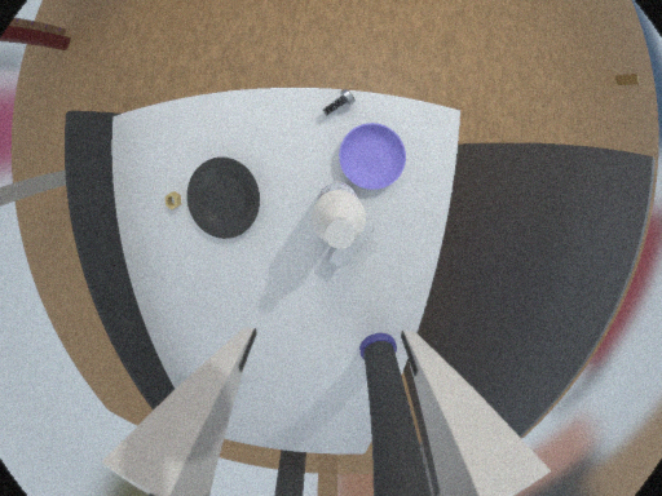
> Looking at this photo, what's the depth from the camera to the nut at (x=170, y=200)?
~425 millimetres
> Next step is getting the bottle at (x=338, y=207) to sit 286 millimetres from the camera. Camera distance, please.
~266 millimetres
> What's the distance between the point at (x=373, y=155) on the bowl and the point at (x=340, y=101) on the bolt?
~110 millimetres
